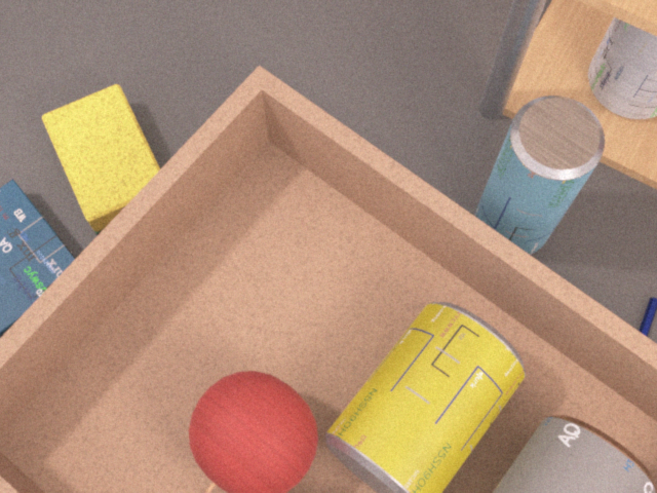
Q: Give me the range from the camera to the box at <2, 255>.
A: 58 cm
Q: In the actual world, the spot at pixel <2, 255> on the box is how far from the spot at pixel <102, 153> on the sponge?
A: 9 cm
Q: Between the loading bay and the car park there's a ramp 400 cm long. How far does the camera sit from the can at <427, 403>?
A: 49 cm
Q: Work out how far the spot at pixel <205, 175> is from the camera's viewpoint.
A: 57 cm
